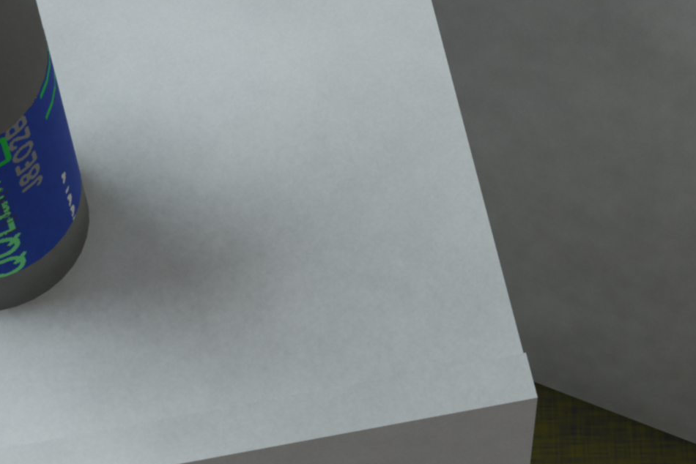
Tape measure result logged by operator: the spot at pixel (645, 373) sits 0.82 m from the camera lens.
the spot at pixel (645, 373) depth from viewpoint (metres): 0.82
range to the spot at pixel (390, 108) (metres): 0.399
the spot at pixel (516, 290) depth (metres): 0.81
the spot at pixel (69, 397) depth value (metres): 0.371
